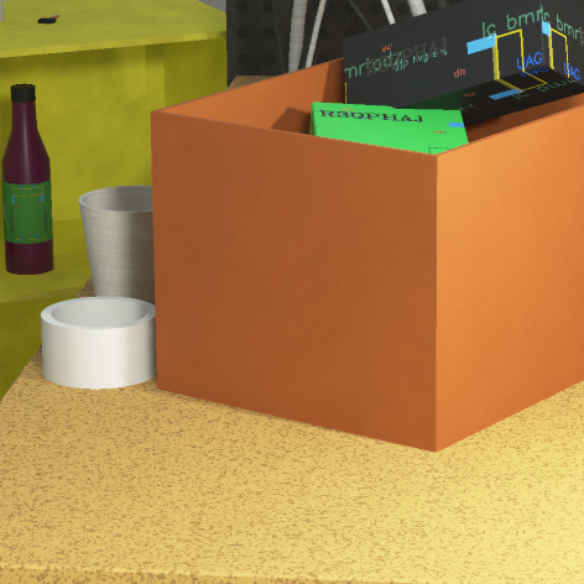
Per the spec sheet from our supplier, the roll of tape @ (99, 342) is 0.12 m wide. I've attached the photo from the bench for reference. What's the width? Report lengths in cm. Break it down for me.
Physical span ≈ 12.0 cm (from the question)
So the width is 12.0 cm.
